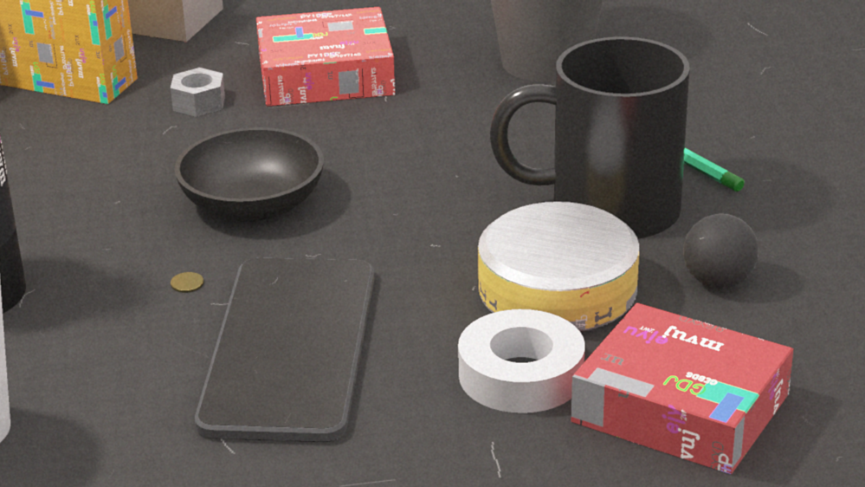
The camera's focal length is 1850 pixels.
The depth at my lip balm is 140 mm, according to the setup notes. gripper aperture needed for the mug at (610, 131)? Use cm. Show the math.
Depth ≈ 103.2 cm
Endpoints: (491, 129), (684, 141)
Apparent span = √((684 − 491)² + (141 − 129)²) = 193 px
Actual span = depth × apparent span / focal length = 103.2 × 193 / 1850 = 10.8 cm
